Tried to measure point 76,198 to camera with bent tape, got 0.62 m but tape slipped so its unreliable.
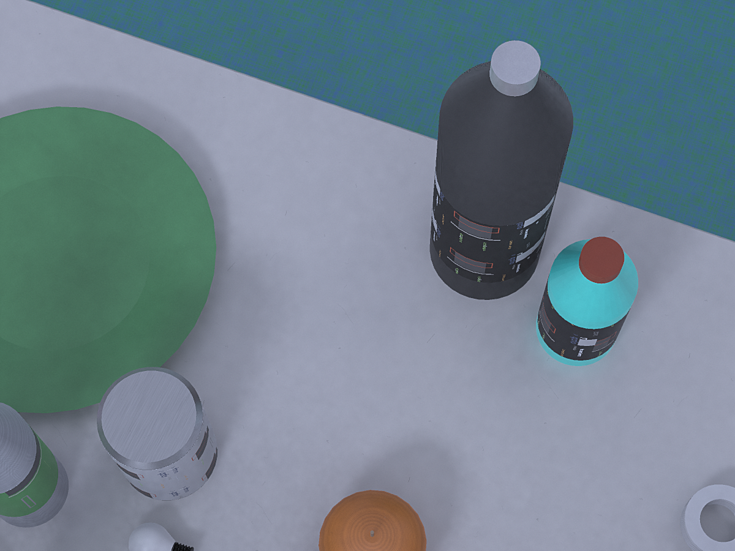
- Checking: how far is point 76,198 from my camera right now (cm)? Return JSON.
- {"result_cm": 124.1}
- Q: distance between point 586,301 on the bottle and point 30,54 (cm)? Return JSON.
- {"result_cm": 52.7}
